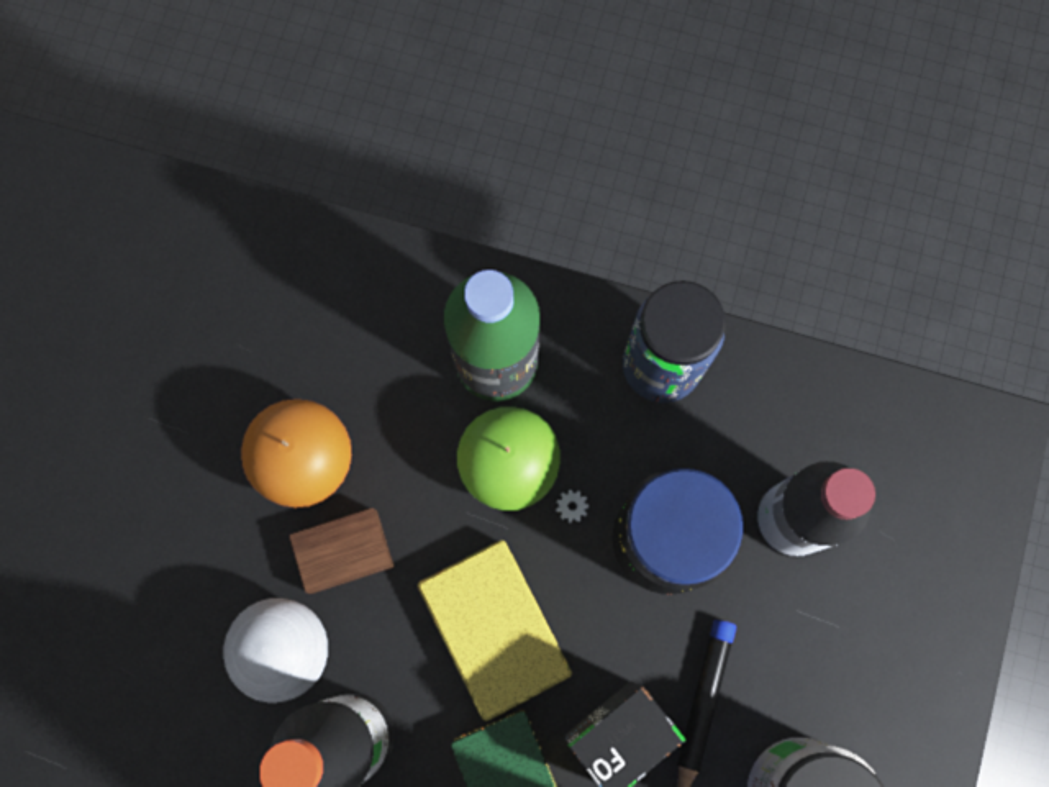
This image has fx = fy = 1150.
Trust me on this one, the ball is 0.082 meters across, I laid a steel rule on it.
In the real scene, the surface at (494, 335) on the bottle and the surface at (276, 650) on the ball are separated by 0.311 meters, point to point.
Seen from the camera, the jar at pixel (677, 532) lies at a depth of 0.907 meters.
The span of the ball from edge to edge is 0.082 meters.
